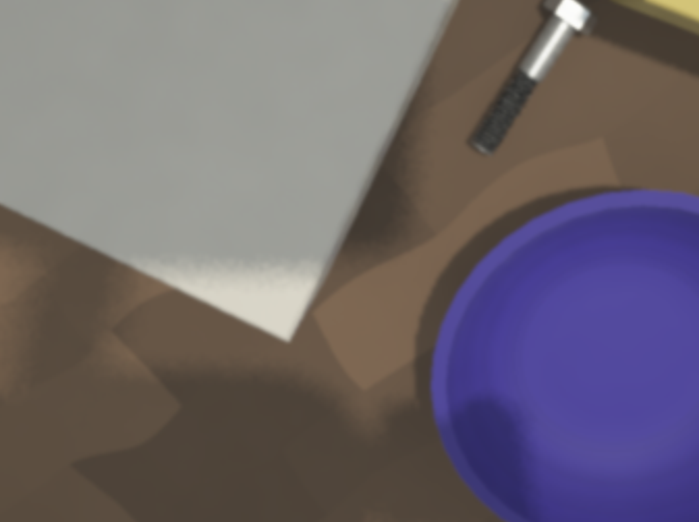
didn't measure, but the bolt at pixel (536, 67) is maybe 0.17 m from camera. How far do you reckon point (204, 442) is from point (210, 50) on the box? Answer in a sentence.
I get 0.105 m.

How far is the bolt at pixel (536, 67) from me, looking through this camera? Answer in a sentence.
I'd estimate 0.176 m.

